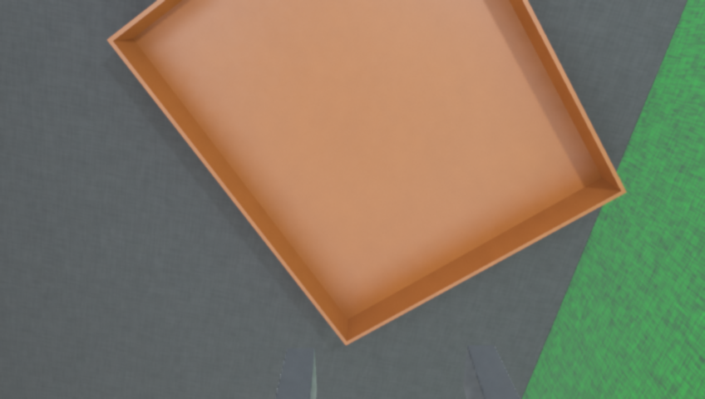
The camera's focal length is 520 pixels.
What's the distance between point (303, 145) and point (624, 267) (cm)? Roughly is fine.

73

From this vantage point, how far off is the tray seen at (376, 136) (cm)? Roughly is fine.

40

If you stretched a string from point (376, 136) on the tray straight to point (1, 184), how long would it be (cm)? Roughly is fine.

30

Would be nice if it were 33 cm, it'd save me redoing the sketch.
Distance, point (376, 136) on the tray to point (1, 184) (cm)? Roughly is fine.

30

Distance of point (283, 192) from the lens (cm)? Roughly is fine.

41

